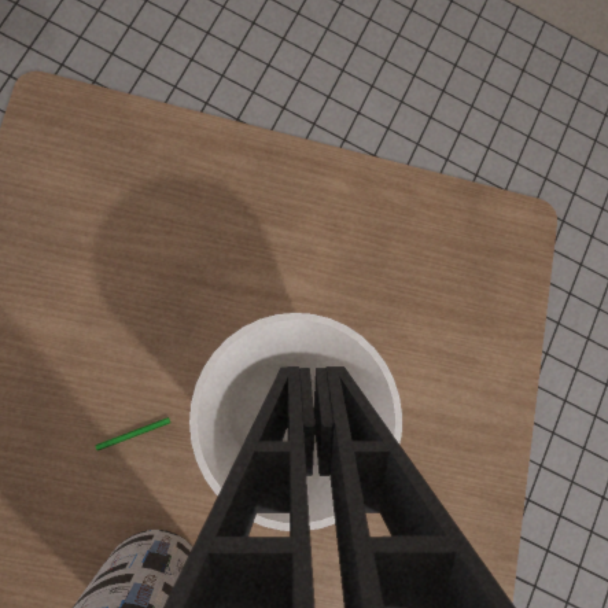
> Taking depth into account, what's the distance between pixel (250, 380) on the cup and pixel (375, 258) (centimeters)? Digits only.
10.8
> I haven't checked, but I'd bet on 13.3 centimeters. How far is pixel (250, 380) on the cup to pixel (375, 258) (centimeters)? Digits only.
10.8
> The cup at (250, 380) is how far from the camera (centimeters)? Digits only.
28.3
